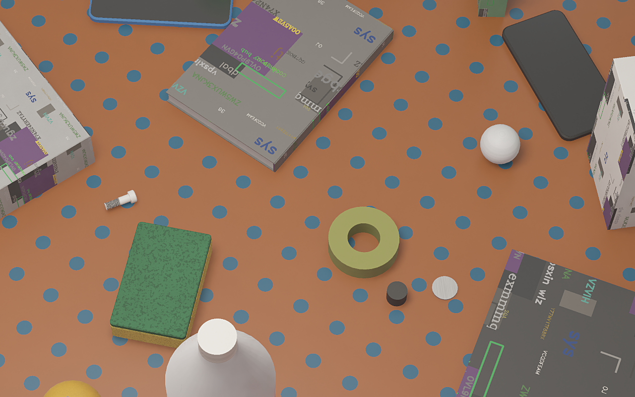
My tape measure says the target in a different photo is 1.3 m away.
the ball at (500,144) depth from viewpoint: 1.74 m
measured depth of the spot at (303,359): 1.66 m
